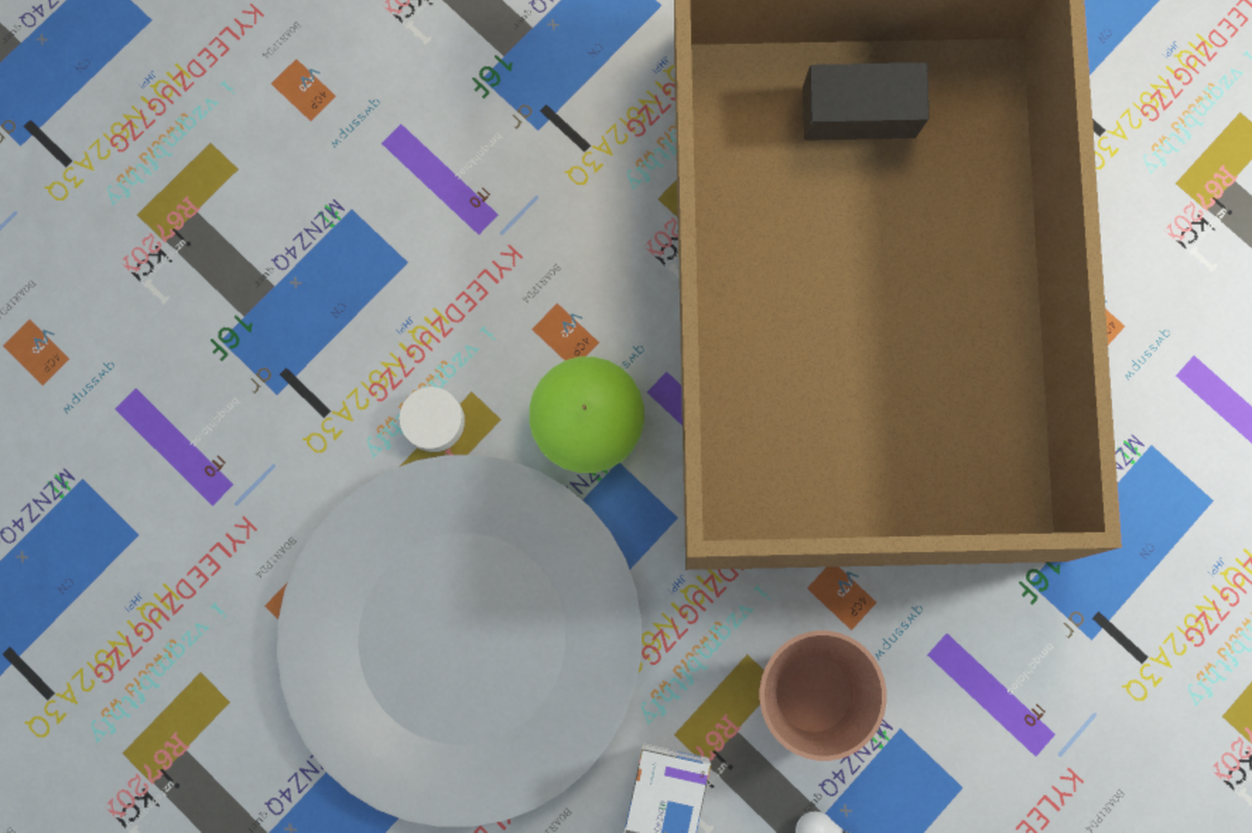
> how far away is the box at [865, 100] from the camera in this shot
1.39 m
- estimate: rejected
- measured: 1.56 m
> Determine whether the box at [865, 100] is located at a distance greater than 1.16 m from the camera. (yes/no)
yes
